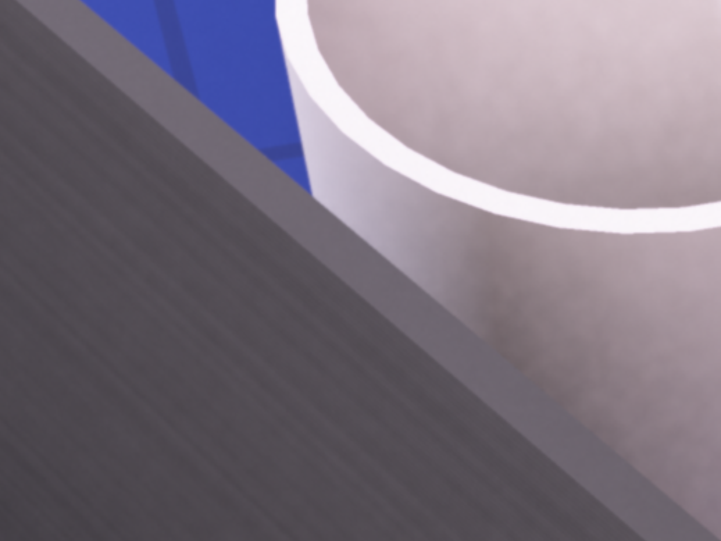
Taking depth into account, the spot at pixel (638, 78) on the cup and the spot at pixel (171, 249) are 9.7 centimeters apart.
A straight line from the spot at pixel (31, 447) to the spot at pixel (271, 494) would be 5.3 centimeters long.
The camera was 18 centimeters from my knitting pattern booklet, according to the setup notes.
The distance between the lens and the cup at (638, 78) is 34.5 centimeters.
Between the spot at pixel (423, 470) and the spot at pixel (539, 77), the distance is 10.9 centimeters.
